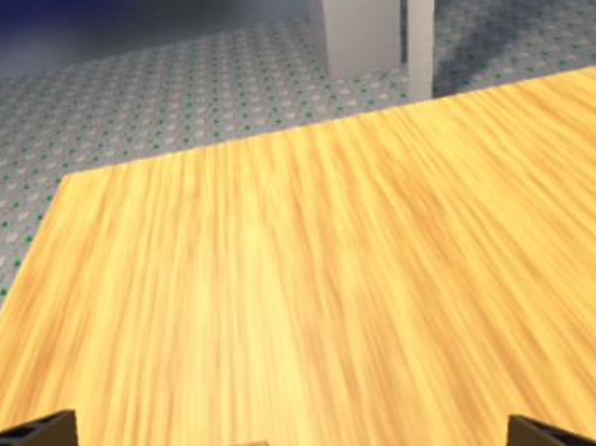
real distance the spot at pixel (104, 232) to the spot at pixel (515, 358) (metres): 0.344
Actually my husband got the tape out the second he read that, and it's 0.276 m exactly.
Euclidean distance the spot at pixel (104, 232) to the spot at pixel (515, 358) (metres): 0.276
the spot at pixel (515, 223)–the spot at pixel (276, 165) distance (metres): 0.18
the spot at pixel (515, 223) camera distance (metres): 0.303
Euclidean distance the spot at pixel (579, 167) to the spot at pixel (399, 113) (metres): 0.153
